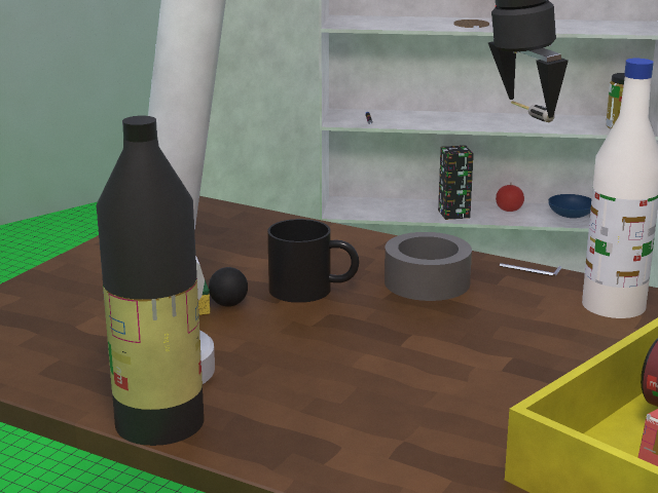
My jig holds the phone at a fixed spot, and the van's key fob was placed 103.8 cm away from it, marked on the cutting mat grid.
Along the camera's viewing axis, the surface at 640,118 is 126.4 cm out.
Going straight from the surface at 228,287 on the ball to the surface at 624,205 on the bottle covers 47 cm.
